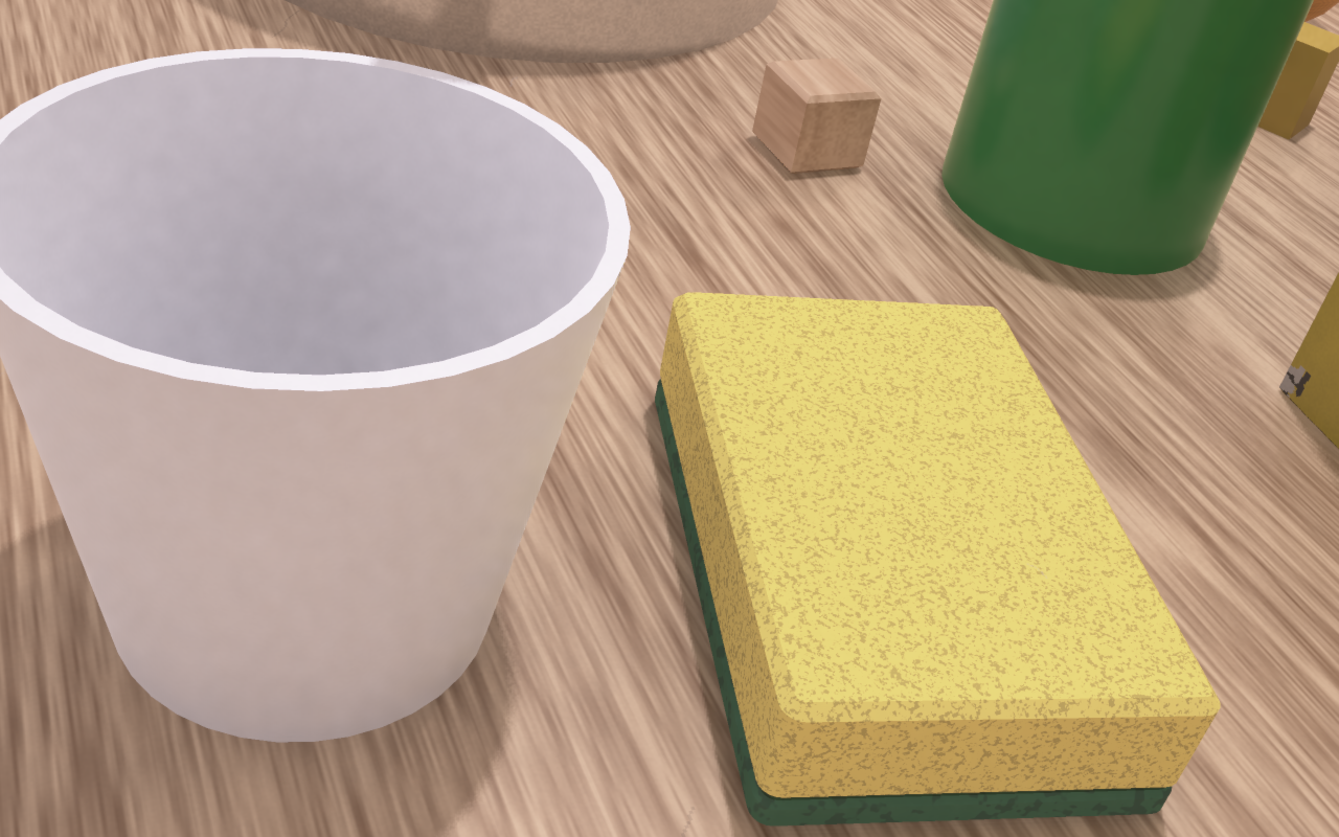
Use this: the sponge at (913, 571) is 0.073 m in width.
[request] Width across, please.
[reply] 0.073 m
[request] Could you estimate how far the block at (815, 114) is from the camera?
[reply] 0.381 m
